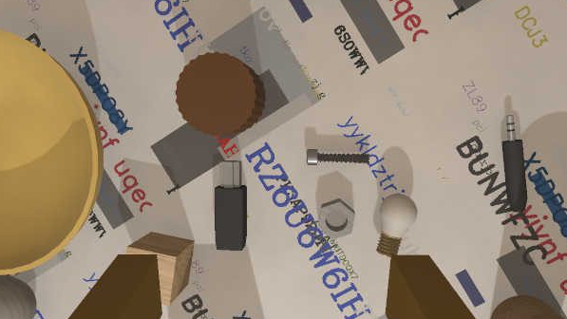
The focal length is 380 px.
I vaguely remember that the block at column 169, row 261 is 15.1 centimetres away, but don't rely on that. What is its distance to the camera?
Approximately 20.8 centimetres
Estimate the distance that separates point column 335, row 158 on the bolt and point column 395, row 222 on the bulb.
Approximately 4.7 centimetres
